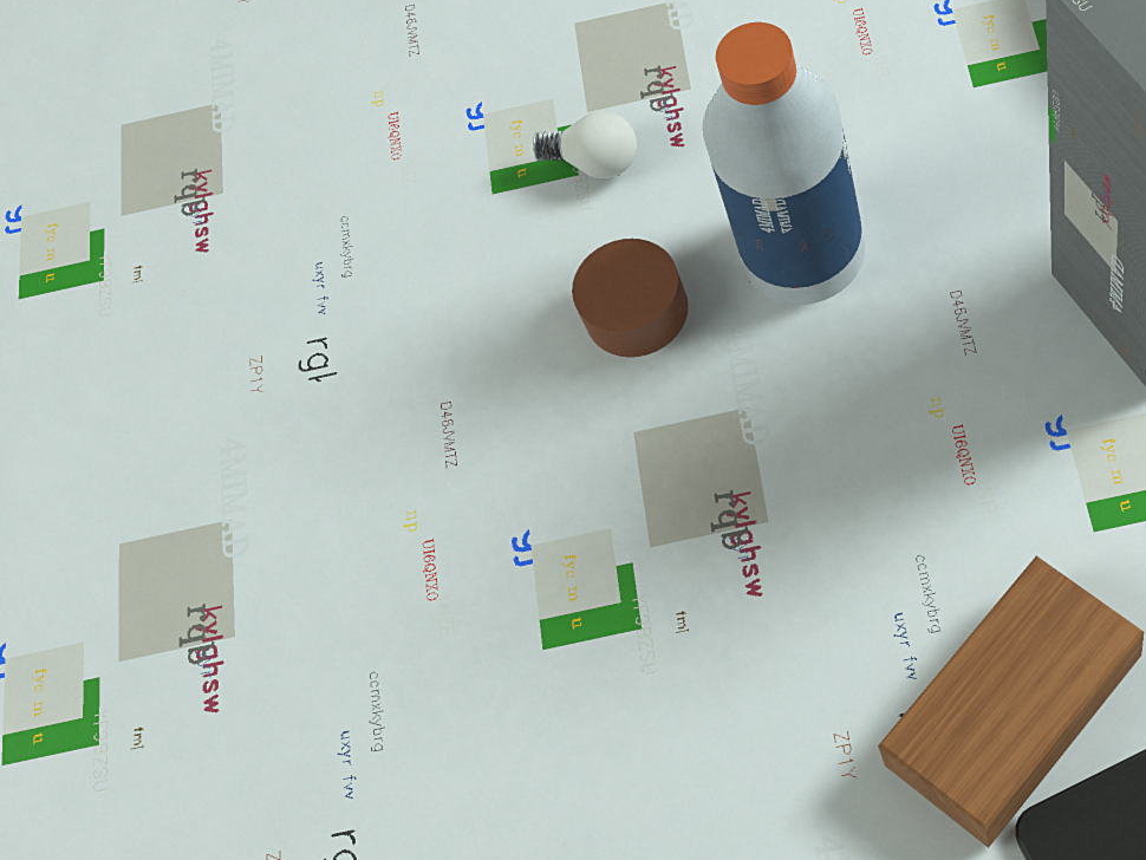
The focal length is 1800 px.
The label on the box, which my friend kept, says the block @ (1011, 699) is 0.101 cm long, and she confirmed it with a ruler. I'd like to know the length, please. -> It looks closer to 0.101 meters, so I'd double-check that 0.101 cm.
